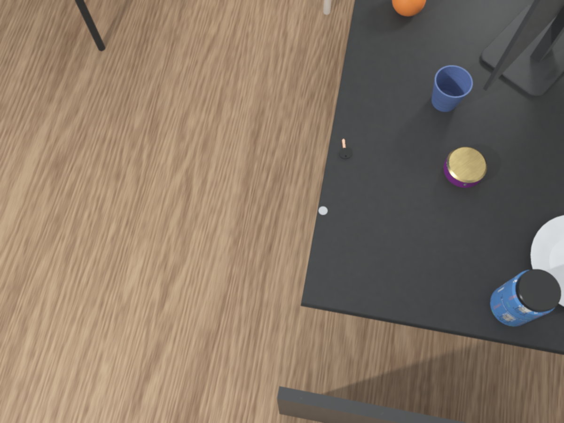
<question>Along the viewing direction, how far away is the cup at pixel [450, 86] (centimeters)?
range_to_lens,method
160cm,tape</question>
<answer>160</answer>
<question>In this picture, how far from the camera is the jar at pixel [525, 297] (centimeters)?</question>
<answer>124.1</answer>
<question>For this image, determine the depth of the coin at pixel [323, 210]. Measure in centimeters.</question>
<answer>149.5</answer>
